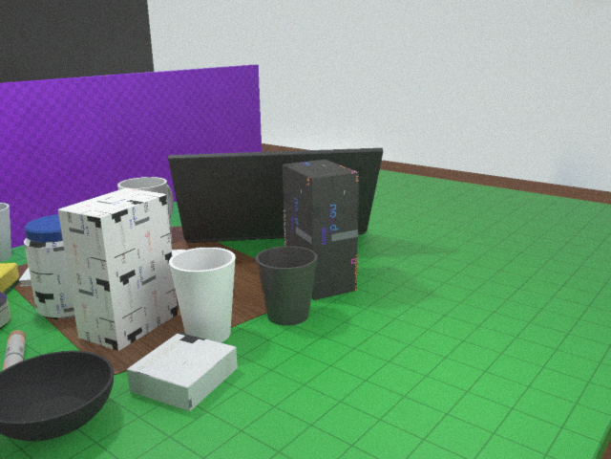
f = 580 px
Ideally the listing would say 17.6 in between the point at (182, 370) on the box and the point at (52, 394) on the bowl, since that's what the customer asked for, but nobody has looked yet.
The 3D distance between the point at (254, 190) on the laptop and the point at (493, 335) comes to 16.8 in.
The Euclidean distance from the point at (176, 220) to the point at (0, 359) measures 20.3 in.
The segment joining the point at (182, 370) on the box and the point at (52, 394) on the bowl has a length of 5.2 in.
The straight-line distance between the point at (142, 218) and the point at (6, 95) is 27.7 in.
